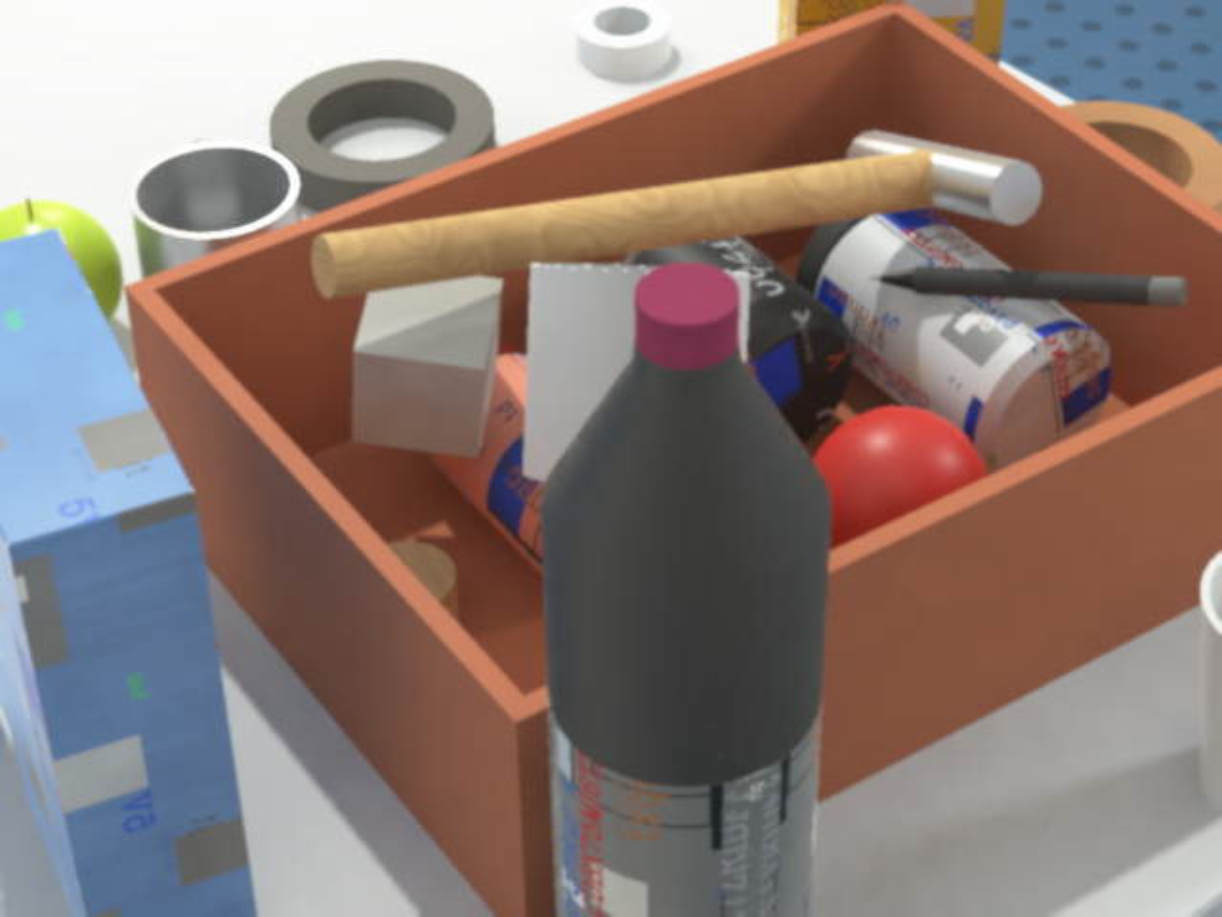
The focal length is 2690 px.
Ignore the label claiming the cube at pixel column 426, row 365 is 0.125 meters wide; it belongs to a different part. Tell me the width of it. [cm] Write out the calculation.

Depth ~ 107.2 cm
Edges: (353, 353), (495, 369)
Span in pixels = sqrt((495 - 353)**2 + (369 - 353)**2) = 143 px
True span = depth * span in pixels / focal length = 107.2 * 143 / 2690 = 5.7 cm
